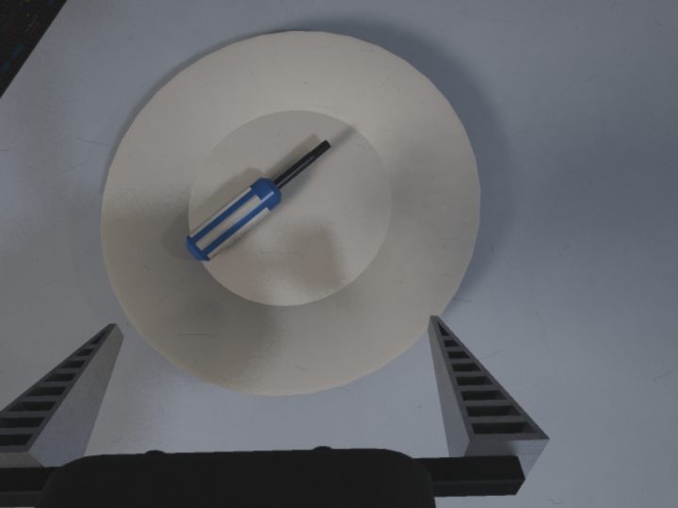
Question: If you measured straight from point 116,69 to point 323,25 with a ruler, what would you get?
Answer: approx 0.12 metres

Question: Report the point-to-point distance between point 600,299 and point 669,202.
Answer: 0.06 metres

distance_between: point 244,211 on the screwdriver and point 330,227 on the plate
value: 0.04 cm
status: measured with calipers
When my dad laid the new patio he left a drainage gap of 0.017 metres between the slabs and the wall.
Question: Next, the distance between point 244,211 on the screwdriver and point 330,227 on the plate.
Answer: I think there's been a mix-up: it looks like 0.04 metres, not 0.04 cm.

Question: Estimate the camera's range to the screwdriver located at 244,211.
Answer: Roughly 0.19 metres from the viewpoint.

